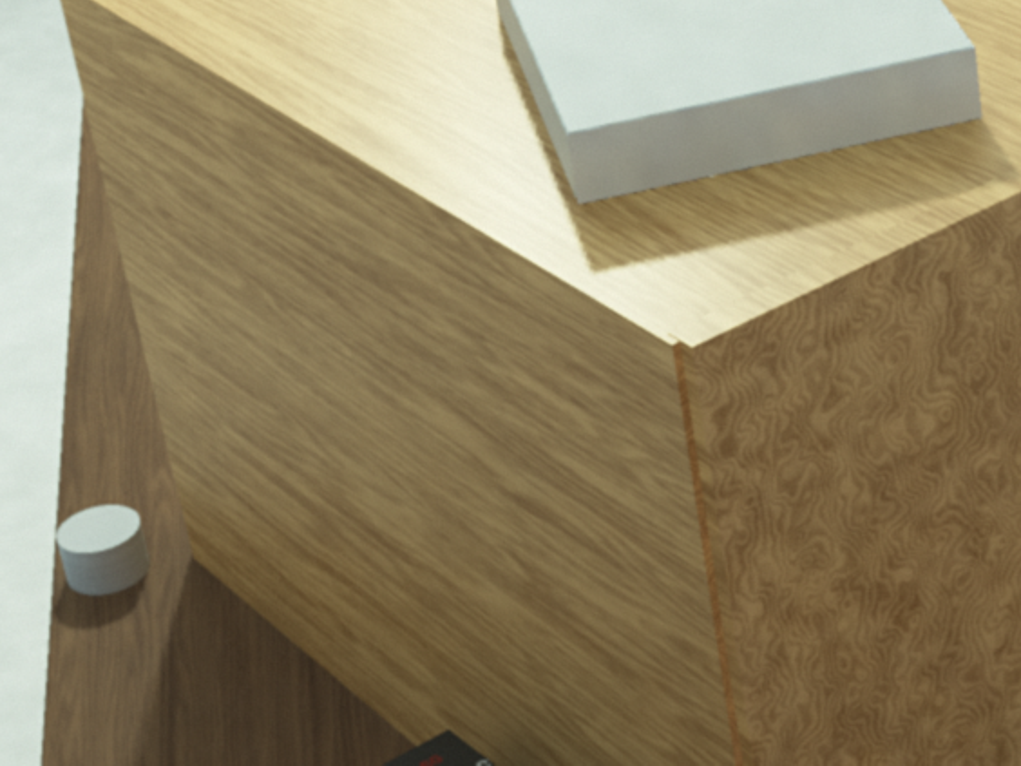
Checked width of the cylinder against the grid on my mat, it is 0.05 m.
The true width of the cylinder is 0.05 m.
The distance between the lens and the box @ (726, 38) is 1.53 m.
